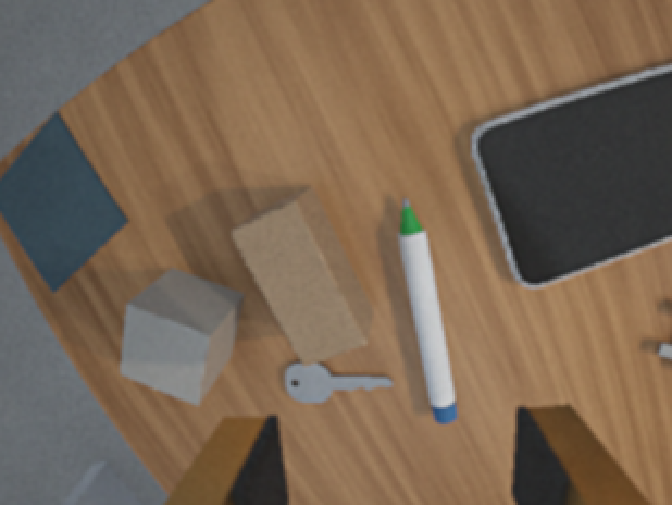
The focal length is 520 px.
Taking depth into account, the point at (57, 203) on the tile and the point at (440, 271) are 19.9 cm apart.
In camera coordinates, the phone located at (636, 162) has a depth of 19.3 cm.
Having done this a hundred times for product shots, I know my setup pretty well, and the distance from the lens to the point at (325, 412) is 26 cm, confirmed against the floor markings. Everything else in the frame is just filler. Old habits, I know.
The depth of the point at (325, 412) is 26 cm.
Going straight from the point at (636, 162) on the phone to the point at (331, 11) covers 14.5 cm.
